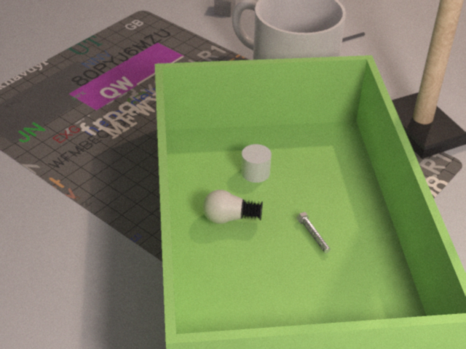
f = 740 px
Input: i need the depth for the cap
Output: 64 centimetres
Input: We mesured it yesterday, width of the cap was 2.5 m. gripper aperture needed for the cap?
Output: About 2.5 centimetres, going by the photo. Is 2.5 m a typo?
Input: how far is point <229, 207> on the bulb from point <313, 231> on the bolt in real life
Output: 7.2 centimetres
